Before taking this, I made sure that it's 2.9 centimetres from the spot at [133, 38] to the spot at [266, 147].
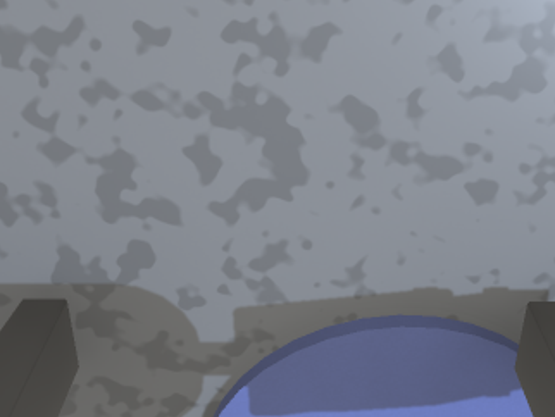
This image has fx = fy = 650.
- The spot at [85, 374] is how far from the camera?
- 14.2 centimetres
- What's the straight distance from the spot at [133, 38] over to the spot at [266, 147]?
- 2.9 centimetres
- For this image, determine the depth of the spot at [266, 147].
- 11.5 centimetres
